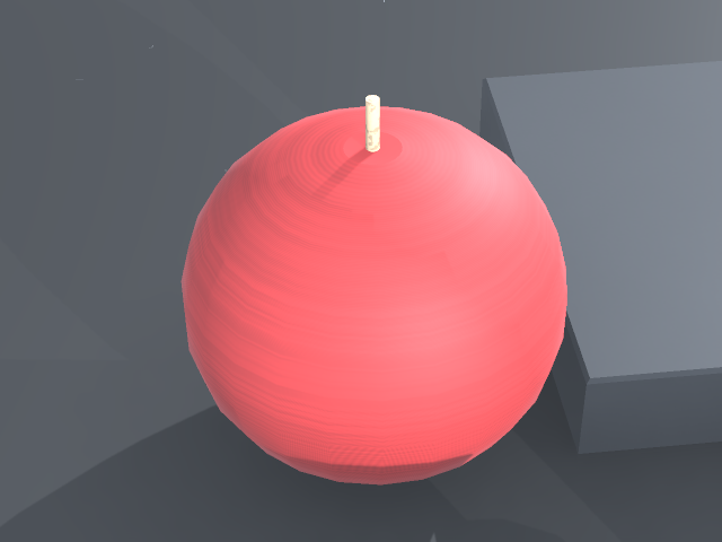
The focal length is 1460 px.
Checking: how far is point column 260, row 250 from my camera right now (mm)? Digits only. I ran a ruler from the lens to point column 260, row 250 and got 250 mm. 250
